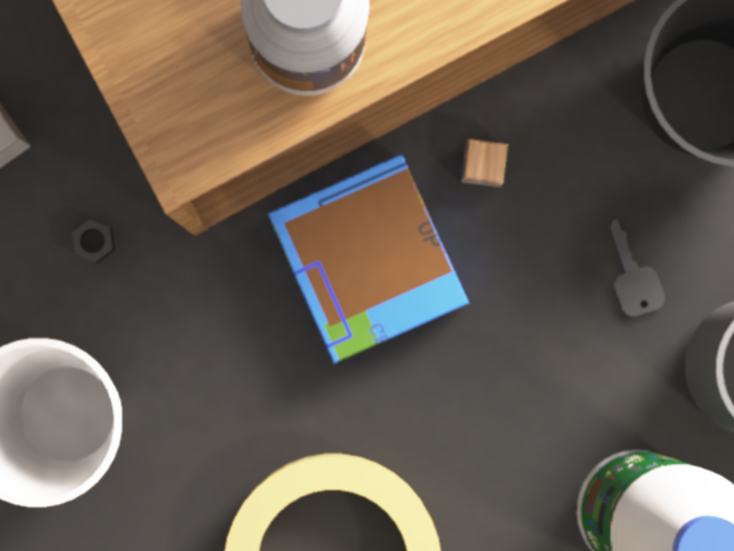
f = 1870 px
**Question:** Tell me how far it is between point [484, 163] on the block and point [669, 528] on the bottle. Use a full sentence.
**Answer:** The Euclidean distance from point [484, 163] on the block to point [669, 528] on the bottle measures 23.2 cm.

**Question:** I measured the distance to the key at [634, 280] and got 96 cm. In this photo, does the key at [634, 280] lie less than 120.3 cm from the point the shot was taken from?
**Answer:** Yes

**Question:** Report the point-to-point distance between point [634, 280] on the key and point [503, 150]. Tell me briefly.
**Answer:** Straight-line distance, point [634, 280] on the key to point [503, 150]: 9.6 cm.

